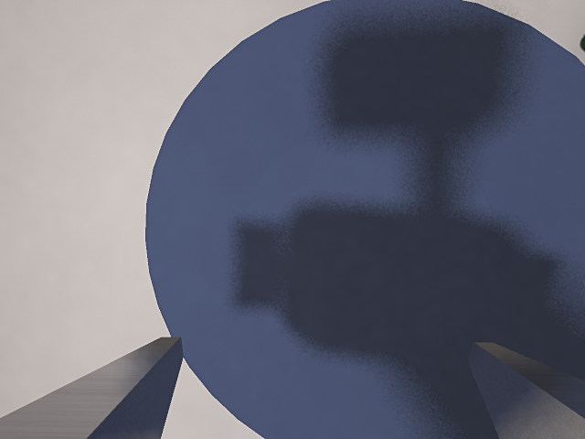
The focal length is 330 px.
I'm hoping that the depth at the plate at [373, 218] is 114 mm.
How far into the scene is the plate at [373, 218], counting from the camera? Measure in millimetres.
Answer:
approximately 146 mm
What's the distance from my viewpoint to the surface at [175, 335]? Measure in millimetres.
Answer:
approximately 165 mm
